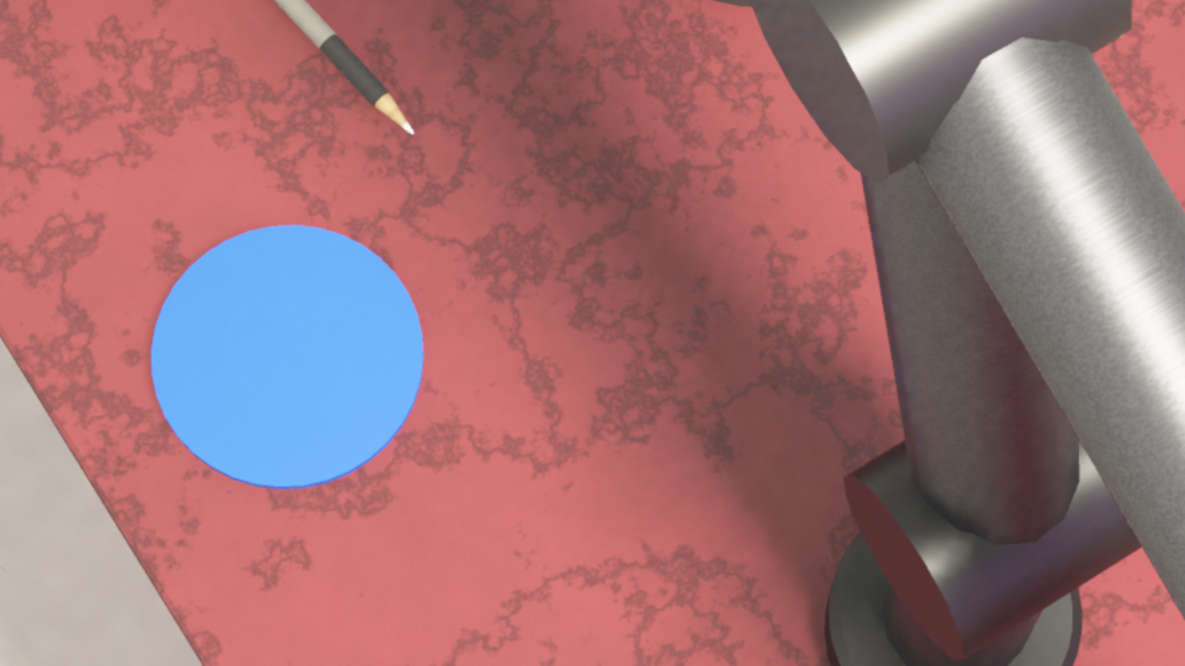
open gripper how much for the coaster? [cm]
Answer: 10 centimeters
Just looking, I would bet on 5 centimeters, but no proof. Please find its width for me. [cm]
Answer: 10 centimeters
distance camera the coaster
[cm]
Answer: 148 centimeters
